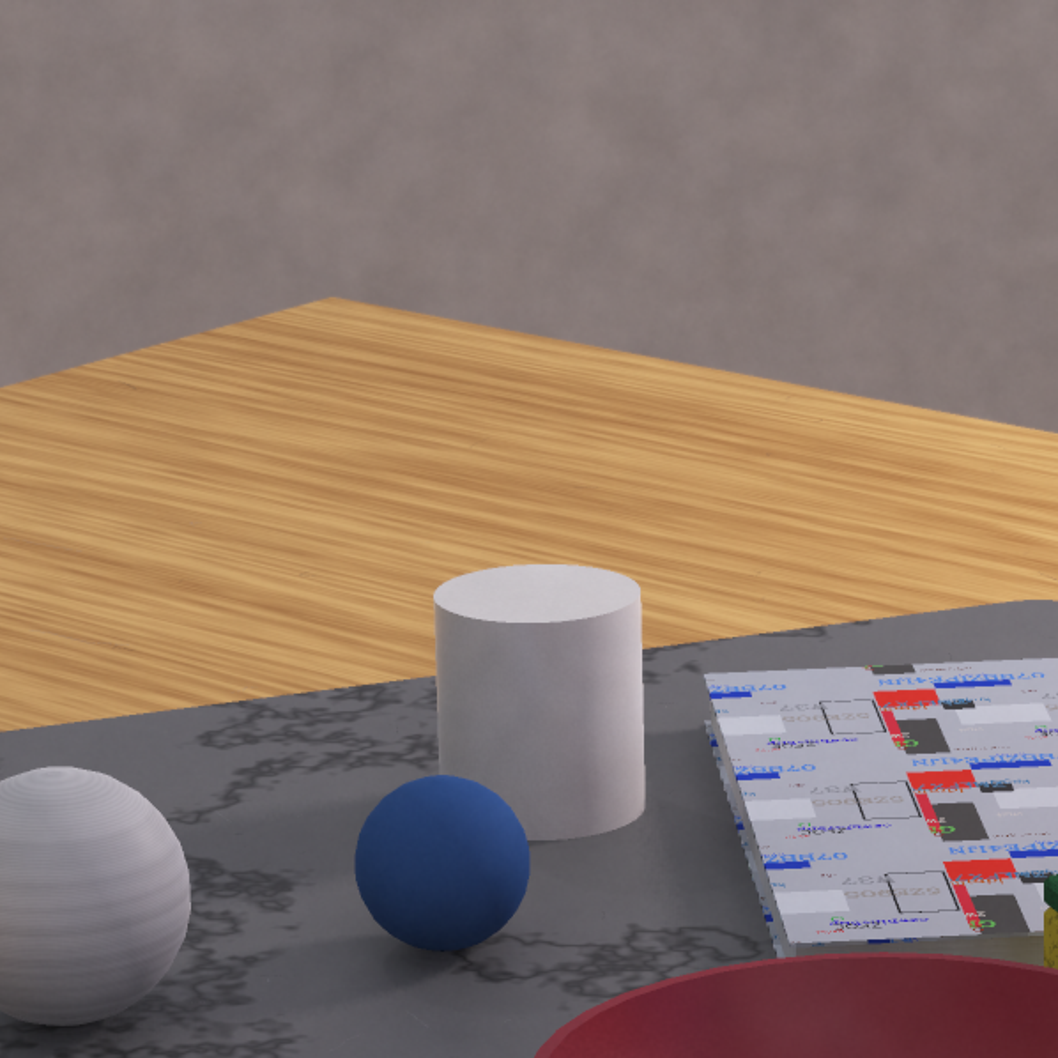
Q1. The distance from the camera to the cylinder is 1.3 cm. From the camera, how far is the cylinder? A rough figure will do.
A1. Roughly 1.3 metres. The 1.3 cm figure must have the wrong number or unit.

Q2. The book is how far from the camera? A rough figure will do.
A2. 1.3 metres

